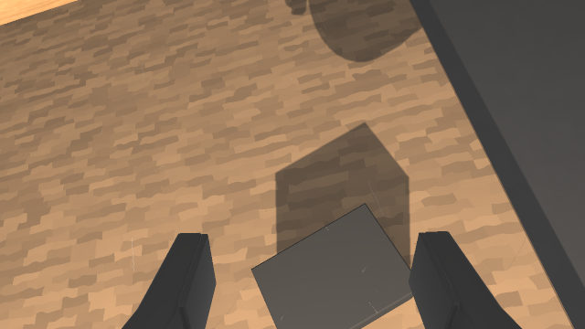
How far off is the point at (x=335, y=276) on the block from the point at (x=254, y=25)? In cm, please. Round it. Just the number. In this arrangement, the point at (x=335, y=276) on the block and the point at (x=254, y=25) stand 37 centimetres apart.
37
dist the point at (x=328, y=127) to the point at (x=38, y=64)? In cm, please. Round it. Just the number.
48
